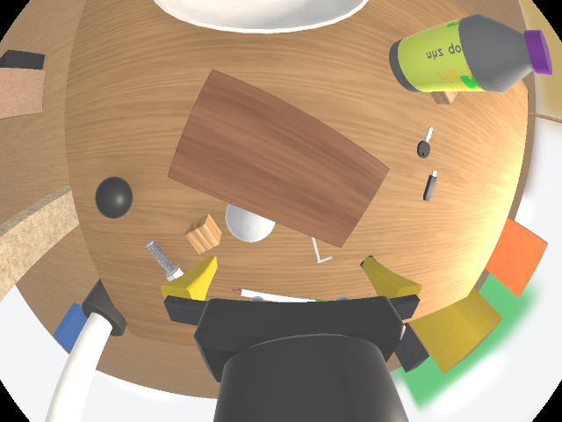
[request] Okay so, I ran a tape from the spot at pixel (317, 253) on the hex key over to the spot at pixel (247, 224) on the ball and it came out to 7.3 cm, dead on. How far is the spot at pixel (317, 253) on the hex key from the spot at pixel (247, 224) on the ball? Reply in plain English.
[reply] 7.3 cm
